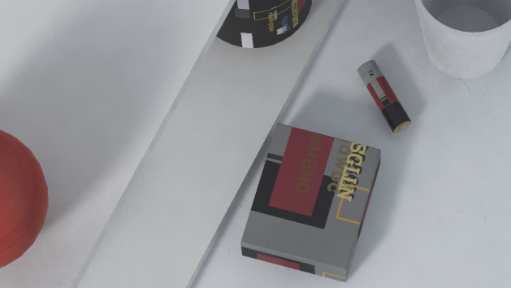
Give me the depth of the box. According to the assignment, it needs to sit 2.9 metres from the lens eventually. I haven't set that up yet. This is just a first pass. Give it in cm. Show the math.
Physical size ≈ 7.3 cm
Edges: (257, 186), (364, 217)
Size in pixels = √((364 - 257)² + (217 - 186)²) = 111 px
Focal length ≈ 2320 px
Distance = focal length · physical size / size in pixels = 2320 · 7.3 / 111 = 152.6 cm
